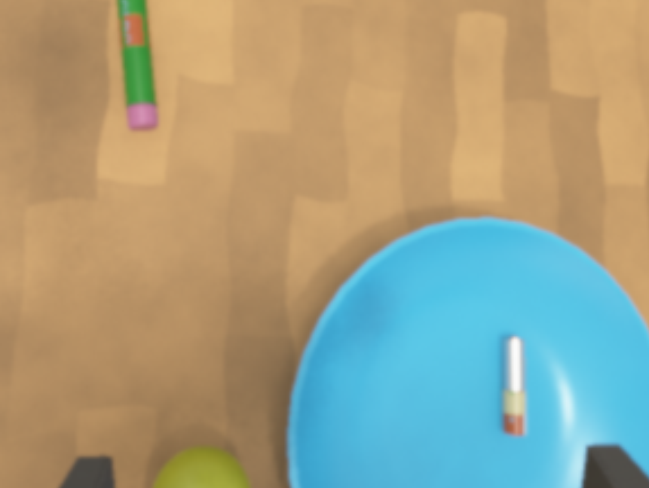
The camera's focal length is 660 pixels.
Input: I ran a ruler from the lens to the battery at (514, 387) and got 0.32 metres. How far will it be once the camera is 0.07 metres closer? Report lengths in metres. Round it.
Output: 0.25
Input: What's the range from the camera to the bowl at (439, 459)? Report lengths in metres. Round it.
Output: 0.32
